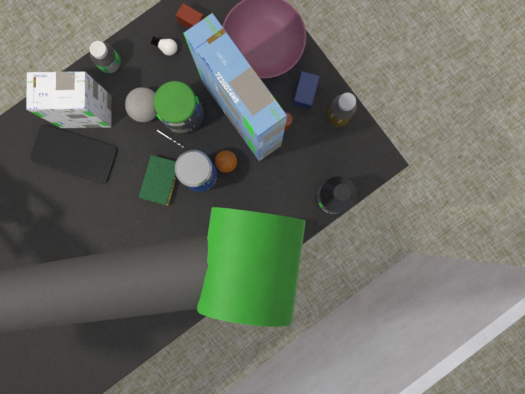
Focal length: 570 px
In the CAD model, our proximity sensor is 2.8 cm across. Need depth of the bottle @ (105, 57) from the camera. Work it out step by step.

Physical span ≈ 4.3 cm
Edge pixels: (96, 64), (114, 50)
Span in the image = sqrt((114 - 96)^2 + (64 - 50)^2) = 23 px
Distance = focal length * physical span / span in the image = 570 * 4.3 / 23 = 106.6 cm
